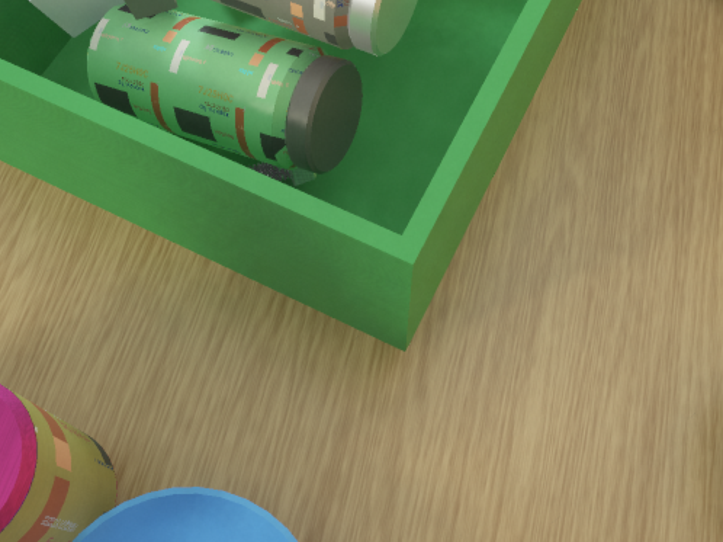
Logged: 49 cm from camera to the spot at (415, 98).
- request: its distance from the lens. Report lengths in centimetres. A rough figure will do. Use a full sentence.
The spot at (415, 98) has a depth from the camera of 49 cm.

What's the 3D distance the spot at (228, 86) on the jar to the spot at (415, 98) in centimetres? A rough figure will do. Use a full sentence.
As the crow flies, the spot at (228, 86) on the jar to the spot at (415, 98) is 14 cm.

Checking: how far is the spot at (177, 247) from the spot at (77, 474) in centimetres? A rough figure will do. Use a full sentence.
The vector from the spot at (177, 247) to the spot at (77, 474) has a length of 15 cm.

